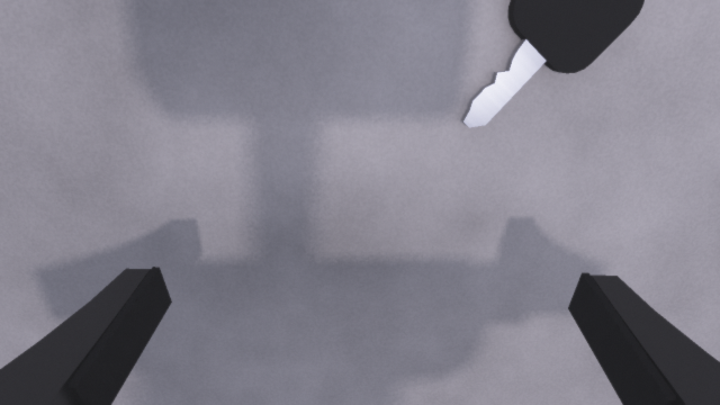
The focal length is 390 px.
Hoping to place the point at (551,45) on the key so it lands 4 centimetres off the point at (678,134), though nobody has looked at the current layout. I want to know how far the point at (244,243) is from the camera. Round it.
11 centimetres

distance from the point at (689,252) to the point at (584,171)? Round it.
5 centimetres

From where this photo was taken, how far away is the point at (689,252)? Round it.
12 centimetres

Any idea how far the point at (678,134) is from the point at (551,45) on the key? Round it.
5 centimetres

